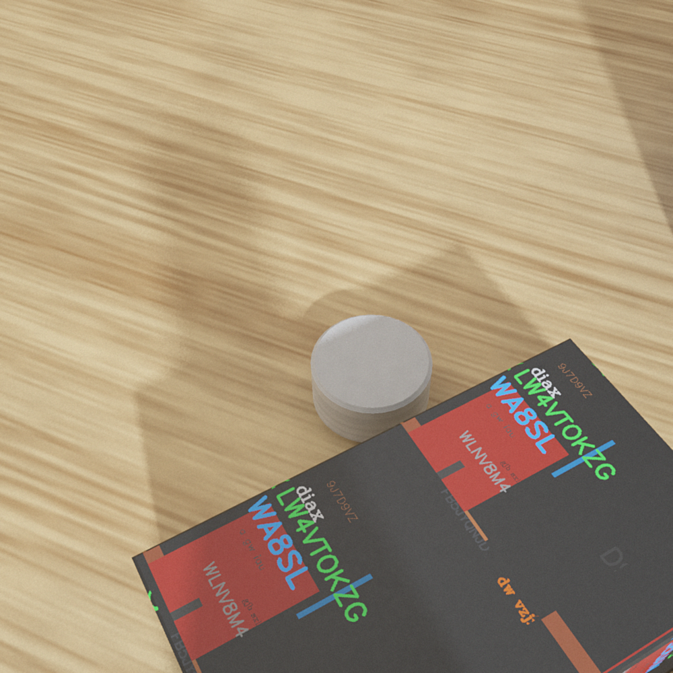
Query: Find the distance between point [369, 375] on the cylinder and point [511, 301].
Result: around 8 cm
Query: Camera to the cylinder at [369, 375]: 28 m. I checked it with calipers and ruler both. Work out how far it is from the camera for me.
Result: It looks closer to 28 cm, so I'd double-check that 28 m.
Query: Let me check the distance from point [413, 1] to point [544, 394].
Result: around 29 cm
